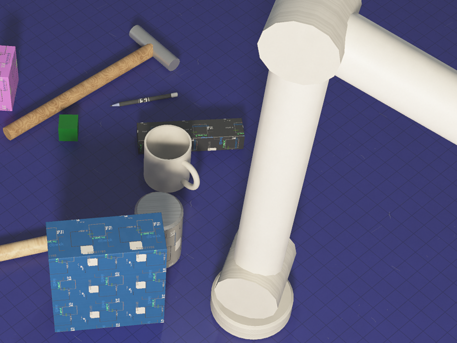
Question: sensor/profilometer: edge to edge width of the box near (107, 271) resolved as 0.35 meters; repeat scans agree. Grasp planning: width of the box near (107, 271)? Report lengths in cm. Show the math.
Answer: Physical size ≈ 35.0 cm (your figure)
So the width is 35.0 cm.
